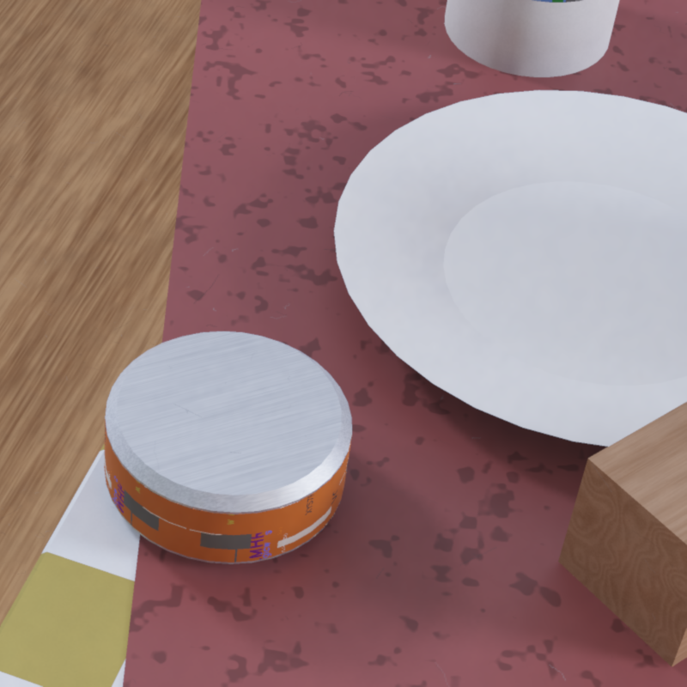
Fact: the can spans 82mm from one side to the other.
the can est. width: 82mm.
